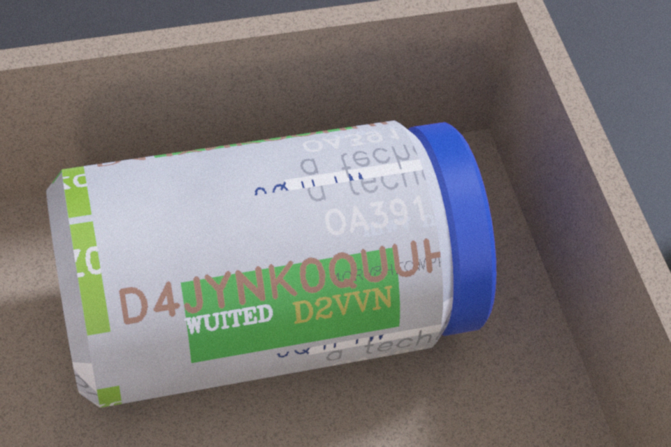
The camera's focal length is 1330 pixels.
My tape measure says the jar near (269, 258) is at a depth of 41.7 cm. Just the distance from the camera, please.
41.7 cm
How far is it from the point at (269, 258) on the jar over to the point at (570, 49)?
Roughly 22.8 cm
